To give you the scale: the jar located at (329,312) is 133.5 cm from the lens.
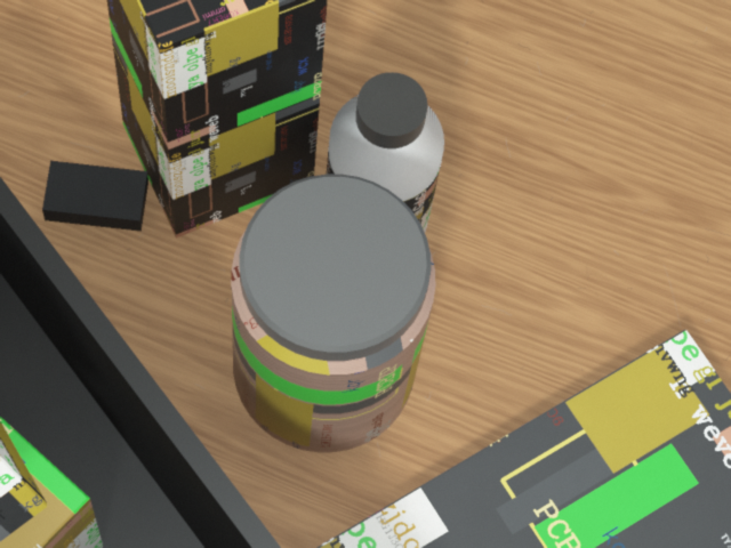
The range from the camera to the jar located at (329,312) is 133.5 cm.
